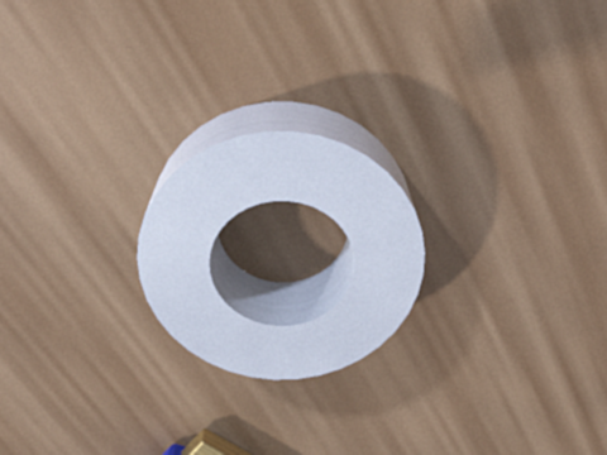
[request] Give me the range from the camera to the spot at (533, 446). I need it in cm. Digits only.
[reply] 21.8
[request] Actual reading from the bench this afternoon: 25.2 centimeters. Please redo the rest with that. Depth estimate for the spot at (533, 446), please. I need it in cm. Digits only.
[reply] 25.2
